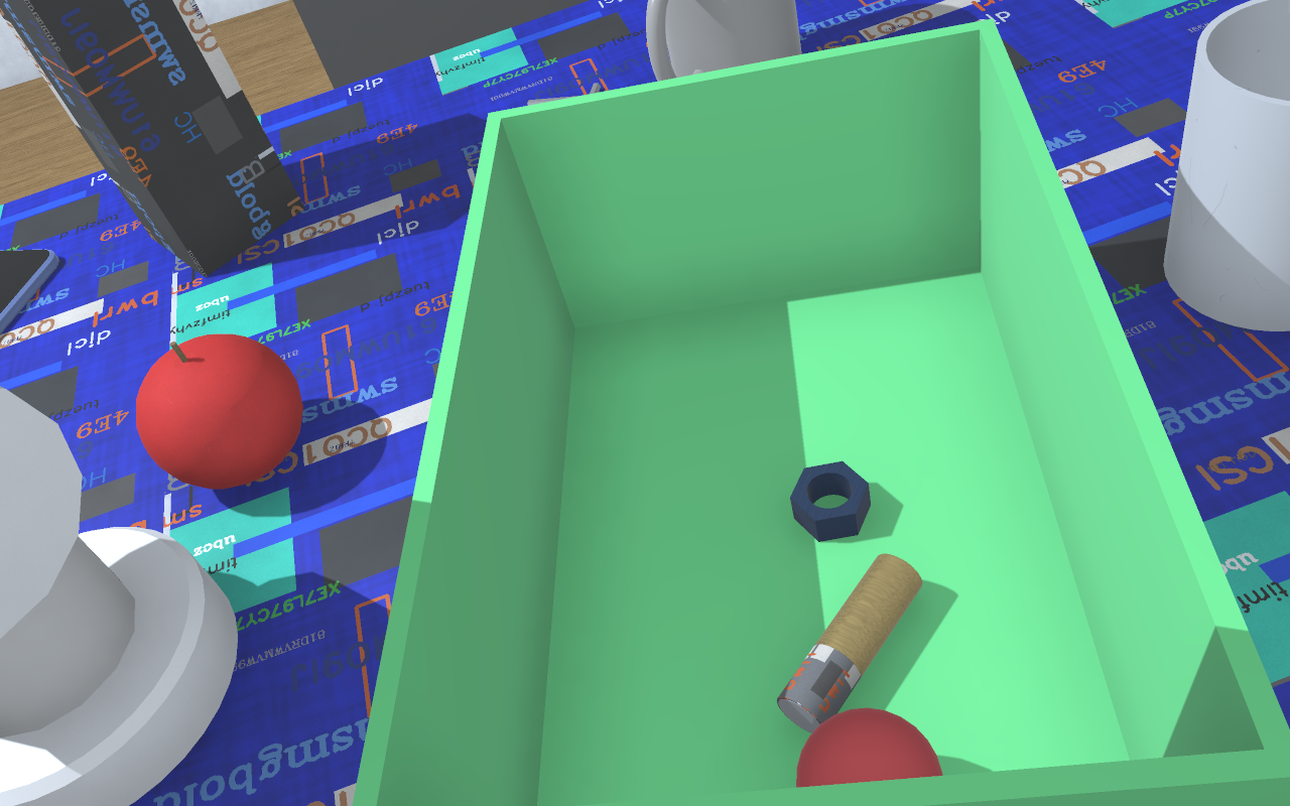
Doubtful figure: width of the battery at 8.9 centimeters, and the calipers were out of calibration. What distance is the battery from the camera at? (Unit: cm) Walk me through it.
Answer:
True size ≈ 1.7 cm
Edges: (828, 627), (873, 658)
Size in pixels = √((873 - 828)² + (658 - 627)²) = 55 px
Focal length ≈ 1120 px
Distance from the camera = focal length · true size / size in pixels = 1120 · 1.7 / 55 = 34.6 cm
